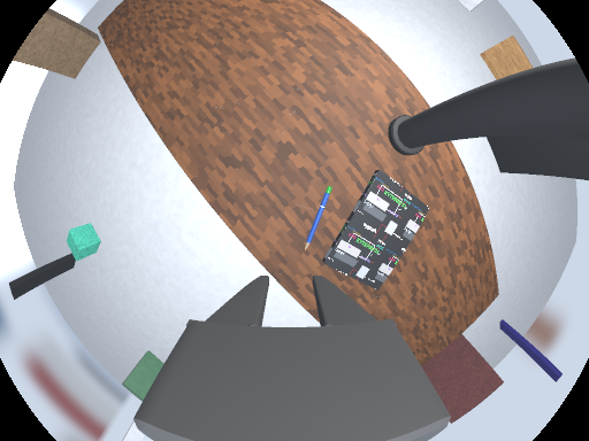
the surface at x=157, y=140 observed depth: 104.6 cm.
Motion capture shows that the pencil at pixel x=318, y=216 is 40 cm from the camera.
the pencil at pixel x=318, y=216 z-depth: 40 cm.
